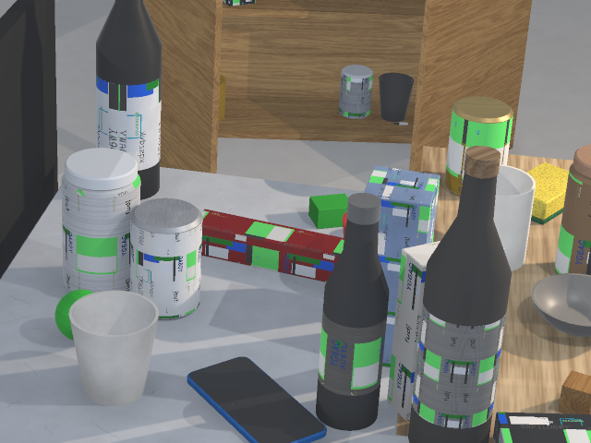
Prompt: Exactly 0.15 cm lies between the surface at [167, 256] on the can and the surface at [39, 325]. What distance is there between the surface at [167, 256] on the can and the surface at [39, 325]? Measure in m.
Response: It looks closer to 0.15 m, so I'd double-check that 0.15 cm.

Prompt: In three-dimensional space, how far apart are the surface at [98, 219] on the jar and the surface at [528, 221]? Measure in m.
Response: 0.49 m

